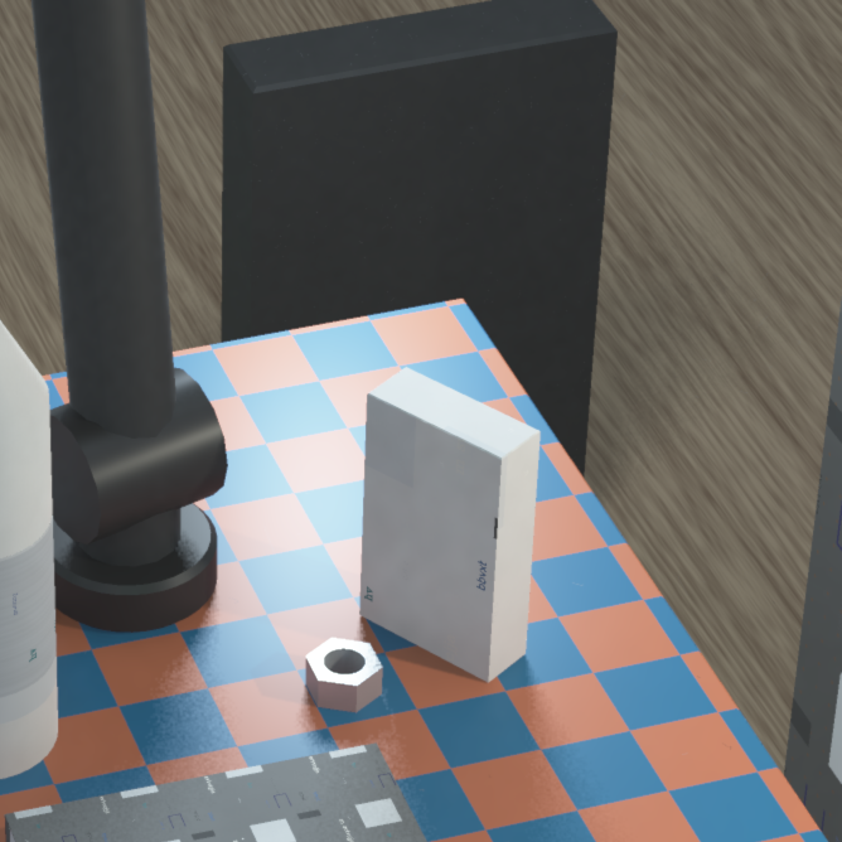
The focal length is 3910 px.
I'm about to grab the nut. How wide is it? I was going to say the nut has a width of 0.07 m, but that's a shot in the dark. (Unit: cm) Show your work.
Distance ≈ 222.0 cm
Opposite edges: (307, 672), (381, 677)
Size in pixels = sqrt((381 - 307)^2 + (677 - 672)^2) = 74 px
True size = distance * size in pixels / focal length = 222.0 * 74 / 3910 = 4.2 cm
